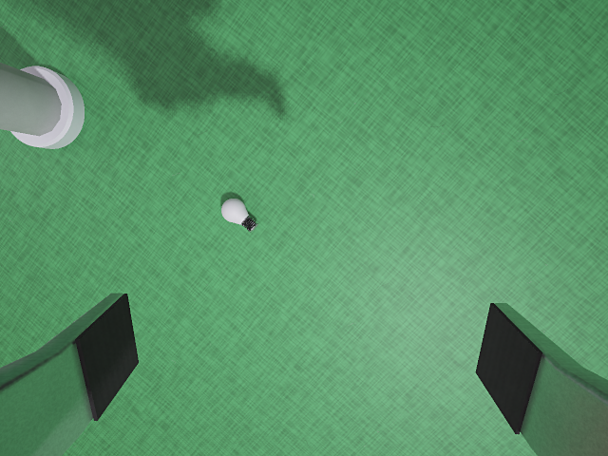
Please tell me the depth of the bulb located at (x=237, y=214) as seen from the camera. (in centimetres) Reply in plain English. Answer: Along the camera's viewing axis, the bulb located at (x=237, y=214) is 36.3 centimetres out.
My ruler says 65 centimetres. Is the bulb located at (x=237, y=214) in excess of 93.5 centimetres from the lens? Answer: no
